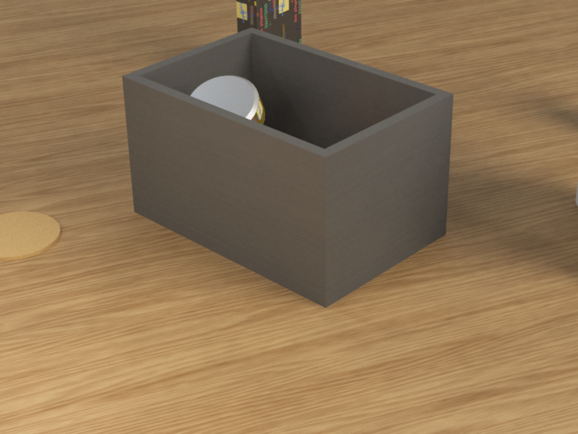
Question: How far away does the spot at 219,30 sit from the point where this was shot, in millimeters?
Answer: 1920

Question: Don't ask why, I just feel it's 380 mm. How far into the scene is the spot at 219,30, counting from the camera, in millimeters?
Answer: 1920

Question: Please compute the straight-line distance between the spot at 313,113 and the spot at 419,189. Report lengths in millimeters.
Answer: 193

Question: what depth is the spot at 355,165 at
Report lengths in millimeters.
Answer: 1175

